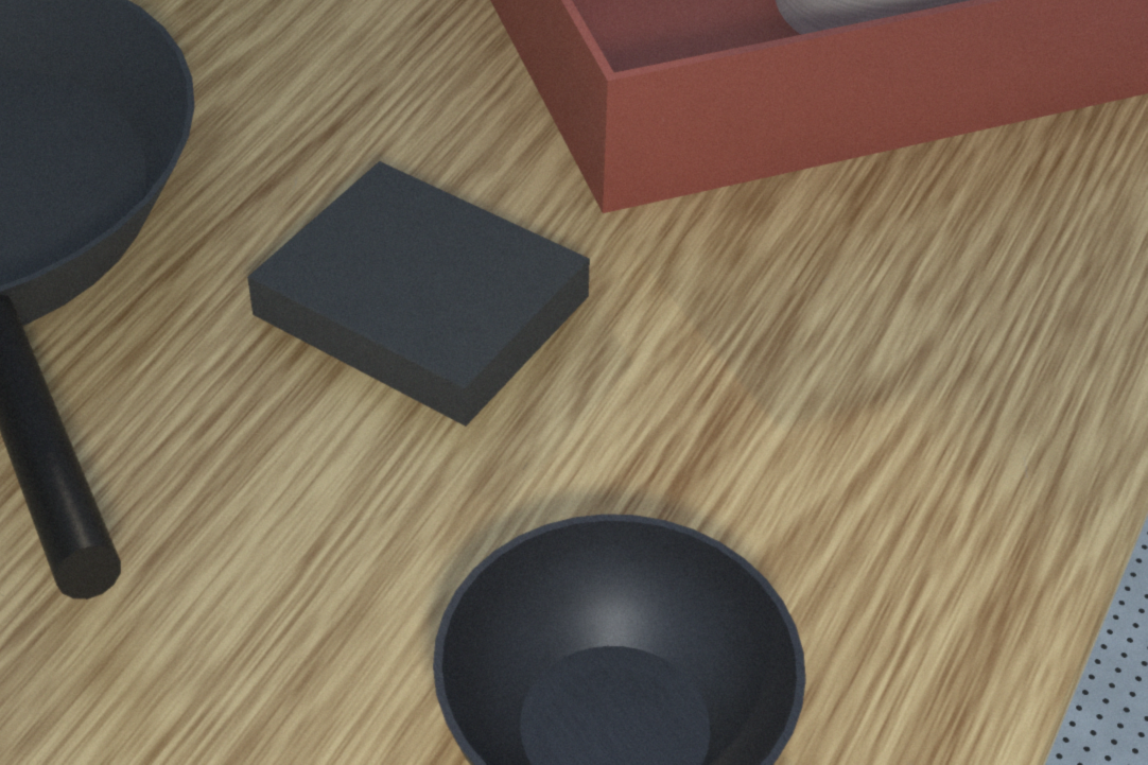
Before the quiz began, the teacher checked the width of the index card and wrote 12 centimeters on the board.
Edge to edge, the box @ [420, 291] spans 11 centimeters.
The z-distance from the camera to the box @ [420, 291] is 77 centimeters.
